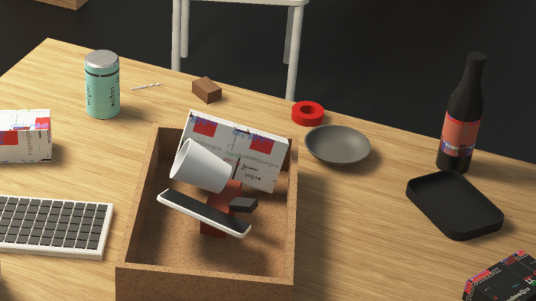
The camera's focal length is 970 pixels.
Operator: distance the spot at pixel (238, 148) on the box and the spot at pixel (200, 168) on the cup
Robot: I'd say 0.1 m.
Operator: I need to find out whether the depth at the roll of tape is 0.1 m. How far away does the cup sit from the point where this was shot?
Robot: Estimated at 1.56 m.
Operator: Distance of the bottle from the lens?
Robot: Its depth is about 1.67 m.
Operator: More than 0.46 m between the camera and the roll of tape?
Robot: Yes
